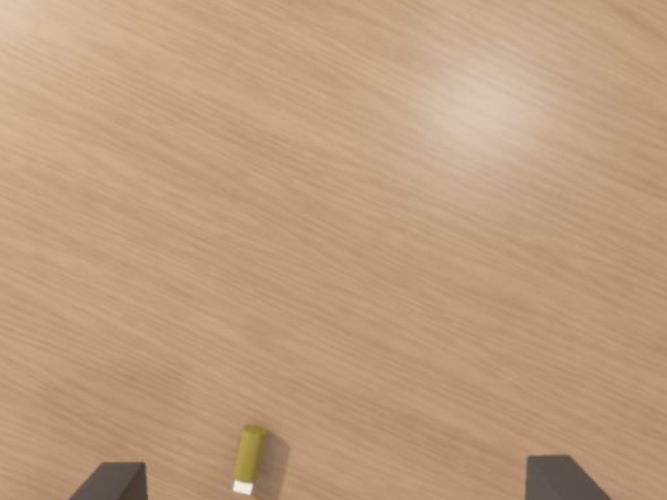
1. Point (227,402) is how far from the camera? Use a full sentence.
Point (227,402) has a depth from the camera of 16.6 in.
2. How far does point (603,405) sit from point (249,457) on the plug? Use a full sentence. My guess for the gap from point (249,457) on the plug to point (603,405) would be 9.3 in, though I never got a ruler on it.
The straight-line distance between point (249,457) on the plug and point (603,405) is 10.1 in.
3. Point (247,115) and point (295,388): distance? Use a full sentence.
Point (247,115) and point (295,388) are 7.7 in apart.
